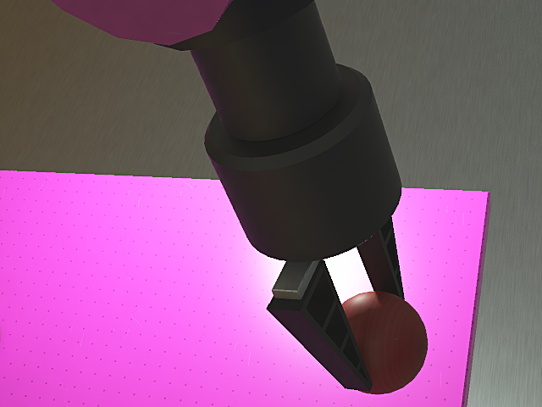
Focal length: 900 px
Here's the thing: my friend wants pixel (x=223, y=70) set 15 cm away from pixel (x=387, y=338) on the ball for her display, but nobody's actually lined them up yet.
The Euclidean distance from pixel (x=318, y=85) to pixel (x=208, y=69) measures 4.6 cm.
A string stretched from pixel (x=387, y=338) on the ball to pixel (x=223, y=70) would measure 18.3 cm.
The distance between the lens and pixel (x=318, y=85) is 37.8 cm.
